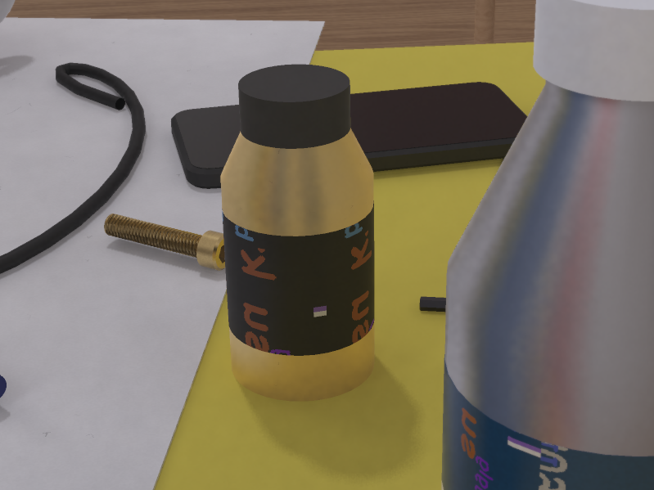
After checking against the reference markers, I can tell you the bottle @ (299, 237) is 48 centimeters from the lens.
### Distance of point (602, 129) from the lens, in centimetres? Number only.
26

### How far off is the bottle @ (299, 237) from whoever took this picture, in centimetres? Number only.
48

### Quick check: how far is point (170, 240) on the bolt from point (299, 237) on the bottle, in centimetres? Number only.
14

